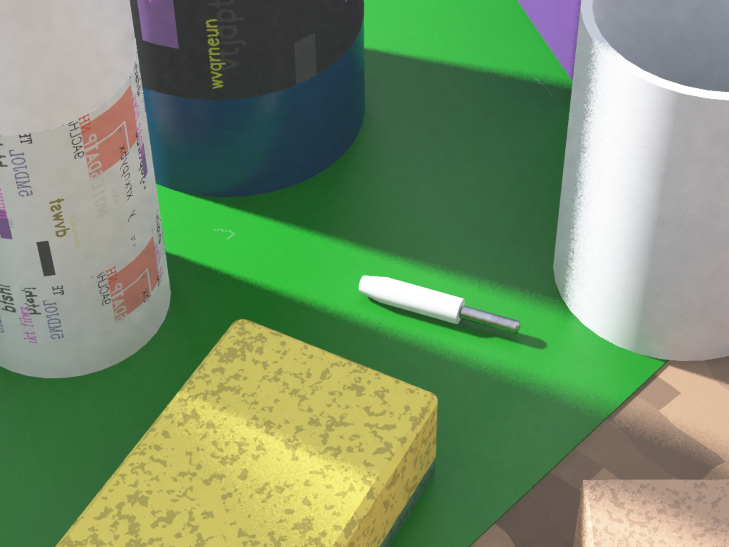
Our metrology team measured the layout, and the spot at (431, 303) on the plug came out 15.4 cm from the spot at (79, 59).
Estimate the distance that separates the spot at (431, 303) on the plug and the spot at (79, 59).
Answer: 15.4 cm
